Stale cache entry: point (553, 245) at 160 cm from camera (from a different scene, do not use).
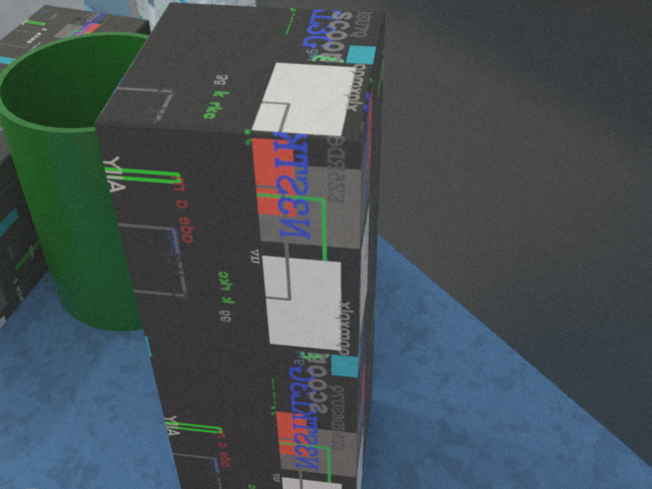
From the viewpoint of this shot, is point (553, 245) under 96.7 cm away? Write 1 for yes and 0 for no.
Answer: 1
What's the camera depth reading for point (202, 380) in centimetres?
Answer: 26.7 cm
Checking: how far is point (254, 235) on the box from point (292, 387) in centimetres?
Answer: 6.4 cm
